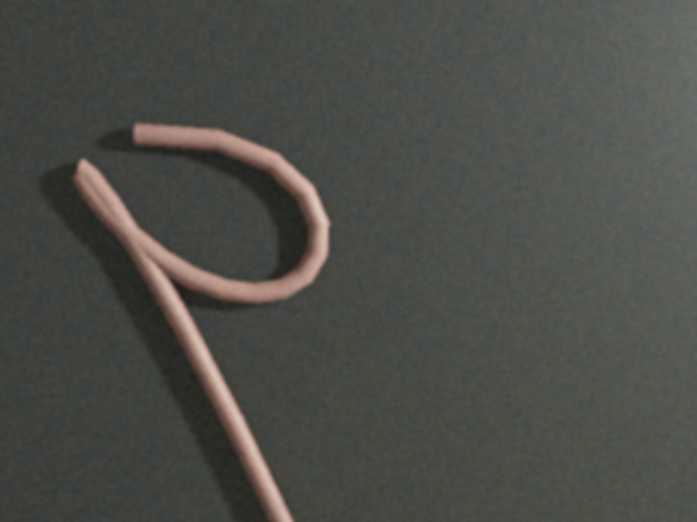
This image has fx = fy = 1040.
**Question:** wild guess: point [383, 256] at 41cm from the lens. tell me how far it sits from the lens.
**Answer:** 34.1cm

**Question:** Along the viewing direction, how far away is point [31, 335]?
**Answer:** 33.7cm

